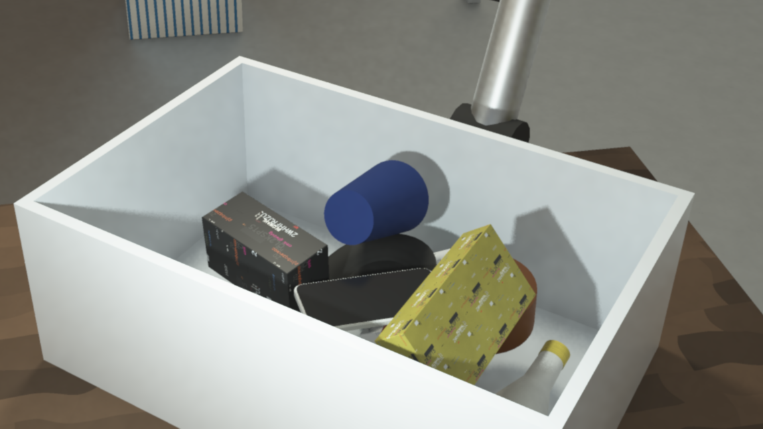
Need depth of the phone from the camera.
roughly 105.2 centimetres

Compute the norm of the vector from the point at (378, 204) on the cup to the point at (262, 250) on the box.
roughly 13.2 centimetres

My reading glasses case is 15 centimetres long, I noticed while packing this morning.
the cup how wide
roughly 7.6 centimetres

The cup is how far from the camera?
roughly 110.9 centimetres

